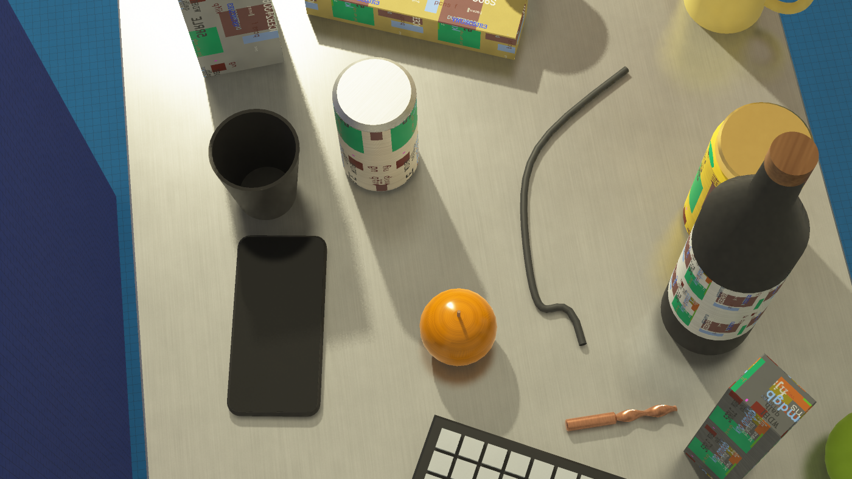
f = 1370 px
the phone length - 6 inches
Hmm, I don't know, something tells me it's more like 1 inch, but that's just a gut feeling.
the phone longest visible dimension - 6 inches
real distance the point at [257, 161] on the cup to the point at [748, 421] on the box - 19 inches
